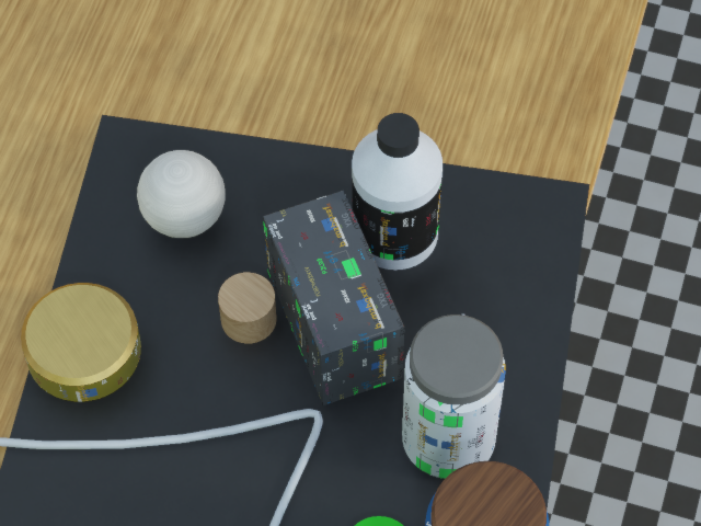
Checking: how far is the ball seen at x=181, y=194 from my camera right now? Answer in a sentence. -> The scene depth at the ball seen at x=181, y=194 is 1.43 m.
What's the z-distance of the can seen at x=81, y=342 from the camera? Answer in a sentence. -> Along the camera's viewing axis, the can seen at x=81, y=342 is 1.4 m out.
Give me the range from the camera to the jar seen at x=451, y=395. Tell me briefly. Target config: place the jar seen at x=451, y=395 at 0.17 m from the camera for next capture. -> The jar seen at x=451, y=395 sits 1.27 m from the camera.
